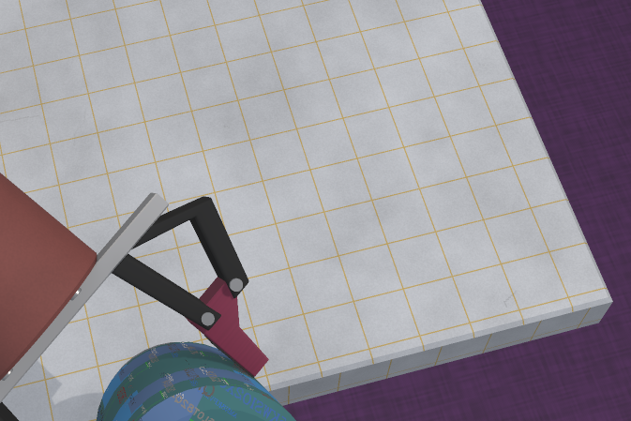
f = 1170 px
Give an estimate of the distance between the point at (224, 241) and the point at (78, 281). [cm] 5.2 cm.
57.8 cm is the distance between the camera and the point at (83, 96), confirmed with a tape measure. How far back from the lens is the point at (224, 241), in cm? 39.6 cm.
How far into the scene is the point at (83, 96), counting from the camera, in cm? 57.8 cm.
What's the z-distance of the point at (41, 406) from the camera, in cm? 50.5 cm.
